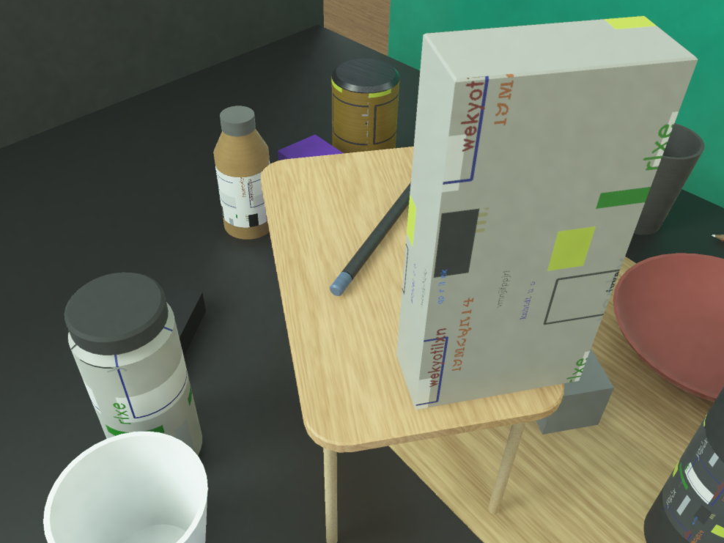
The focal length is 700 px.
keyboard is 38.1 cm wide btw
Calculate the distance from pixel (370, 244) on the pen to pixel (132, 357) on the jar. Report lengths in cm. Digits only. 15.6
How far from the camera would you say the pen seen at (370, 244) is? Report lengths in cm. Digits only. 43.5
